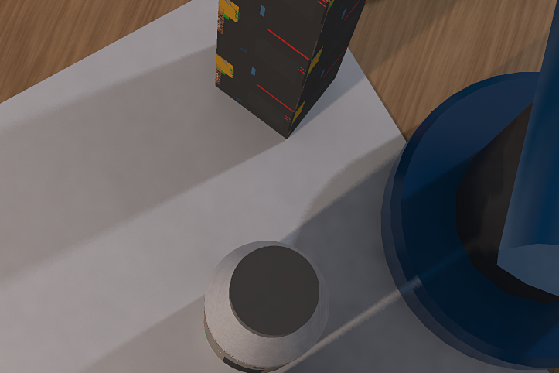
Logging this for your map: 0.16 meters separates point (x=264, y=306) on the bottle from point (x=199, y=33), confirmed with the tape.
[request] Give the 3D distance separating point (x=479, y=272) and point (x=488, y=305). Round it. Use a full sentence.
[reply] Taking depth into account, point (x=479, y=272) and point (x=488, y=305) are 0.01 meters apart.
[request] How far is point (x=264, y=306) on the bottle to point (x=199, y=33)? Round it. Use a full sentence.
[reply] Point (x=264, y=306) on the bottle and point (x=199, y=33) are 0.16 meters apart.
